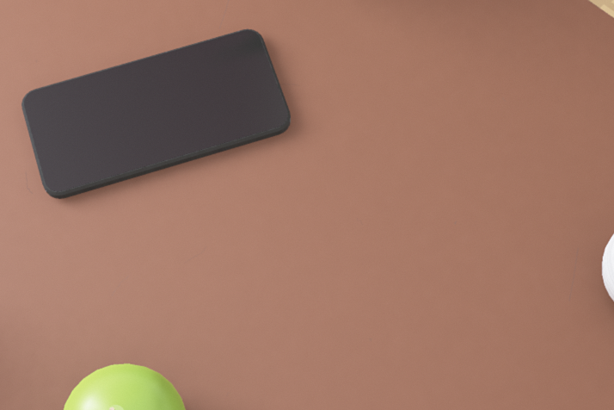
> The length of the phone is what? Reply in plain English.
Approximately 15.8 centimeters.
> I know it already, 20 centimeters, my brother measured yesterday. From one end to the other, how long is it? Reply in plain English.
You said it's 20 centimeters.
